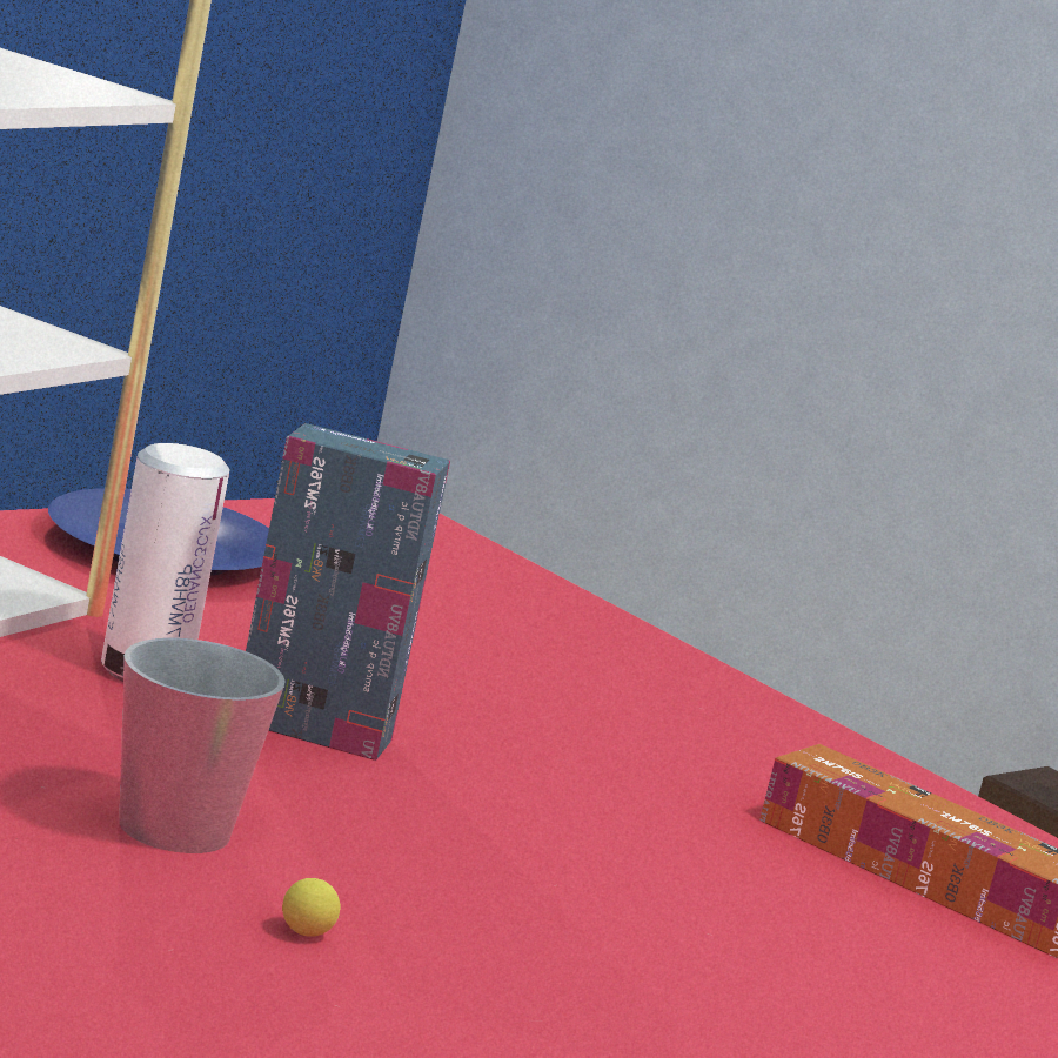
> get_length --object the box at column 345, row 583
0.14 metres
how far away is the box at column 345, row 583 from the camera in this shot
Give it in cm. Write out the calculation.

True size ≈ 14.0 cm (your figure)
Endpoints: (307, 741), (370, 439)
Apparent size = √((370 - 307)² + (741 - 439)²) = 309 px
Focal length ≈ 2900 px
Depth = focal length × true size / apparent size = 2900 × 14.0 / 309 = 131.4 cm
